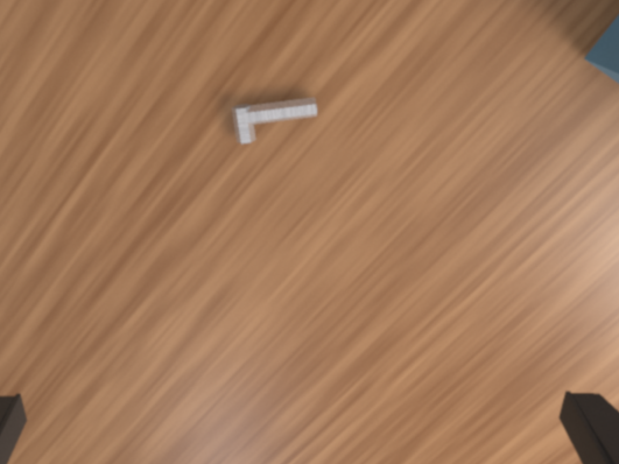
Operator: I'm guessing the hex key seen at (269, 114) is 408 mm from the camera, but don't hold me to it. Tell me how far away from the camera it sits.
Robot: roughly 292 mm
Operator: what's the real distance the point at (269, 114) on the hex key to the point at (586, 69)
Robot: roughly 142 mm
